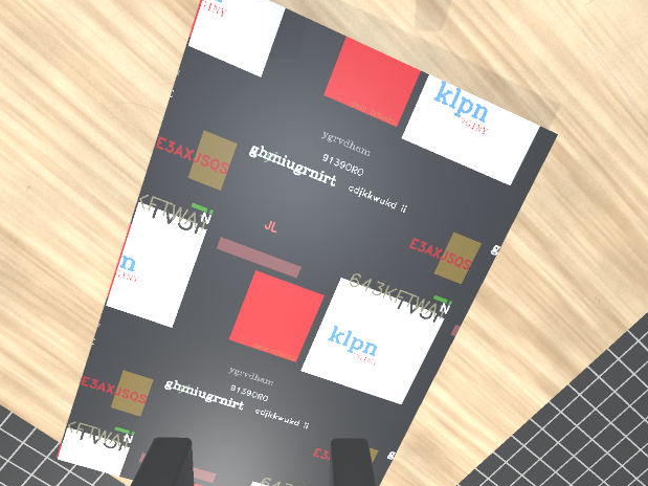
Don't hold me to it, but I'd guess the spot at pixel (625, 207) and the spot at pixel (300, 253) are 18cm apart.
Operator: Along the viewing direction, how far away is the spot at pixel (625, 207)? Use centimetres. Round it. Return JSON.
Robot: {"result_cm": 21}
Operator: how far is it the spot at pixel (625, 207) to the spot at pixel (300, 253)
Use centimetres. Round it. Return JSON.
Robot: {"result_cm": 15}
